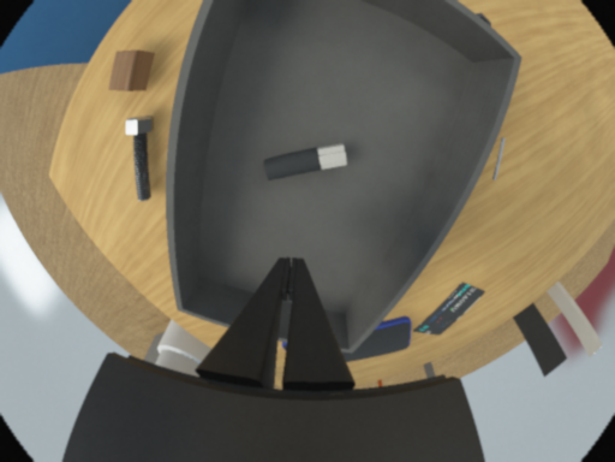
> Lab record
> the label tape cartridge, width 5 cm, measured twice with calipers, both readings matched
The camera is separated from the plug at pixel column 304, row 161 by 11.9 cm.
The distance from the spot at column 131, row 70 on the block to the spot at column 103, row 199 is 13 cm.
